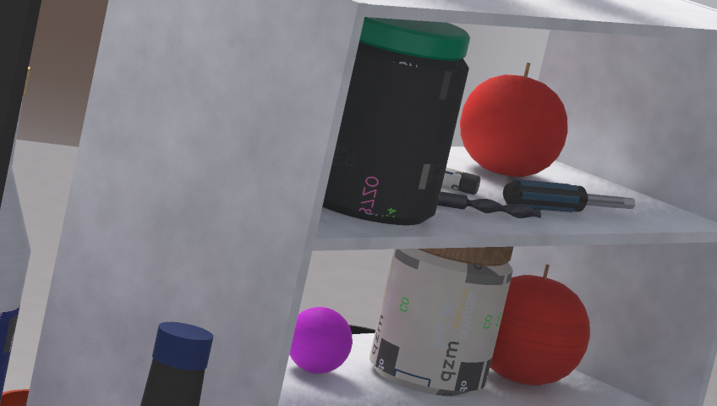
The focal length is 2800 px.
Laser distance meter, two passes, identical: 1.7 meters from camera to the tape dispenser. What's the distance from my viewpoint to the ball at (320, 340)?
1.78 meters
